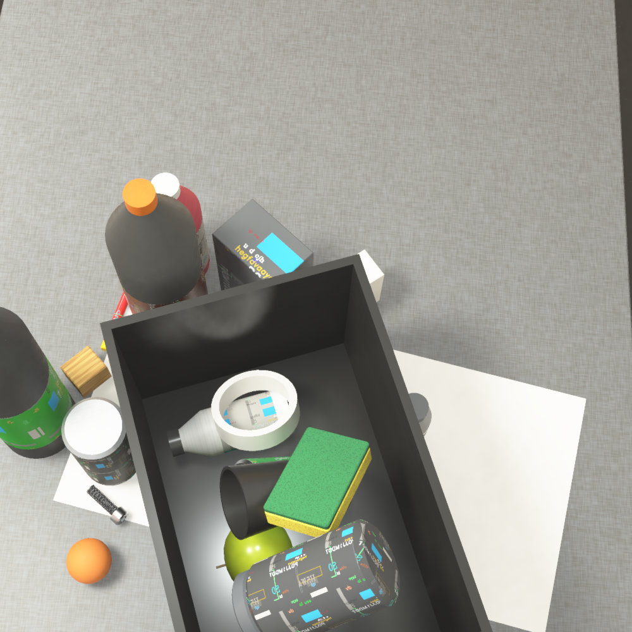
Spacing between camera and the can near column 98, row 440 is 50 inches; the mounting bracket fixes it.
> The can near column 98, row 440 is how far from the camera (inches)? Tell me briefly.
The can near column 98, row 440 is at a depth of 50 inches.
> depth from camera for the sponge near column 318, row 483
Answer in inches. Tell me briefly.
The depth of the sponge near column 318, row 483 is 45.9 inches.
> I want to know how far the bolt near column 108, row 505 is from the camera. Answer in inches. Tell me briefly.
Measured from the camera, the bolt near column 108, row 505 is 54 inches away.
